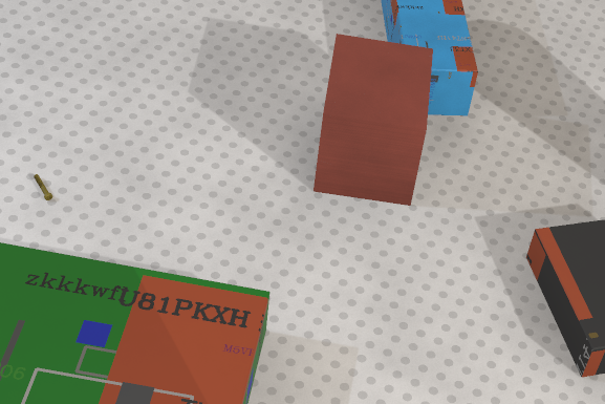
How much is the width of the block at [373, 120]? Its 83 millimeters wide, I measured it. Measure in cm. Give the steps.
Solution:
Actual span ≈ 8.3 cm (given)
So the width is 8.3 cm.
